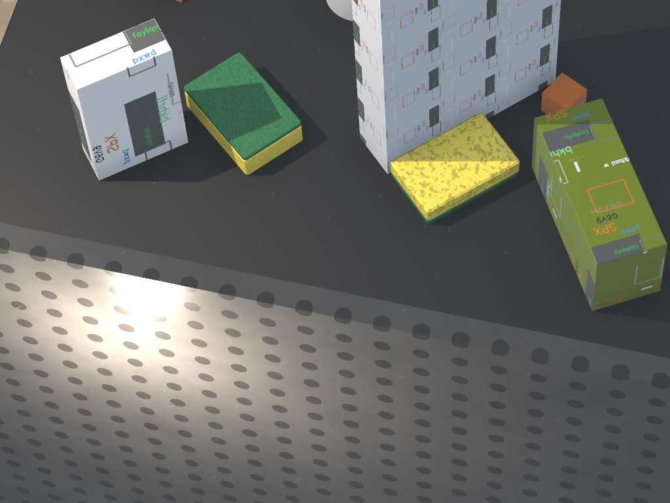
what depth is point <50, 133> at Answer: 2.39 meters.
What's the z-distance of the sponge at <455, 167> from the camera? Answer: 2.32 meters.
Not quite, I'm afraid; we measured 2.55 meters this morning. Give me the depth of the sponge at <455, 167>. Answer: 2.55 meters.
